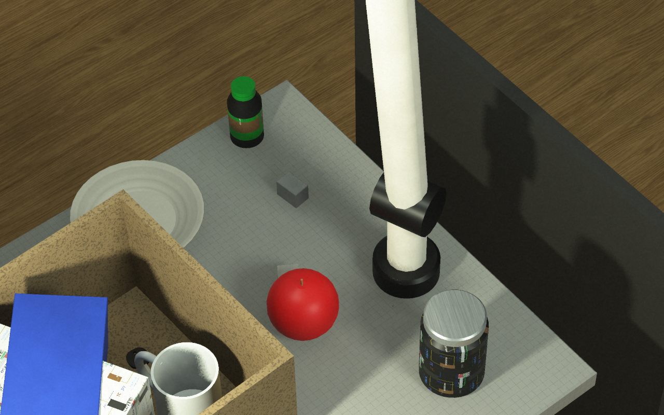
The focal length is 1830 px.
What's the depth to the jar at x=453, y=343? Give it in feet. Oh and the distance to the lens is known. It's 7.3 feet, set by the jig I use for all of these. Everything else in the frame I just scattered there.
7.3 feet
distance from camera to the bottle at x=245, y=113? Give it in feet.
8.3 feet
